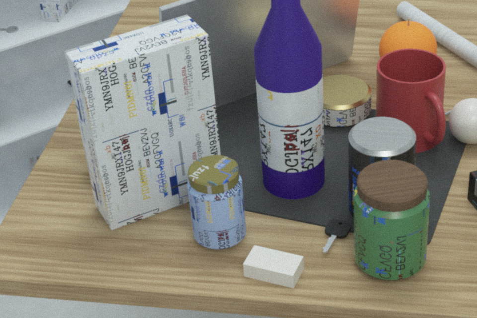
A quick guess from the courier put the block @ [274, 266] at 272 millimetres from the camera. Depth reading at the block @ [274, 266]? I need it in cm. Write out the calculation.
Actual span ≈ 3.7 cm
Edges: (269, 282), (277, 250)
Apparent span = √((277 - 269)² + (282 - 250)²) = 33 px
Focal length ≈ 960 px
Distance = focal length · actual span / apparent span = 960 · 3.7 / 33 = 107.6 cm
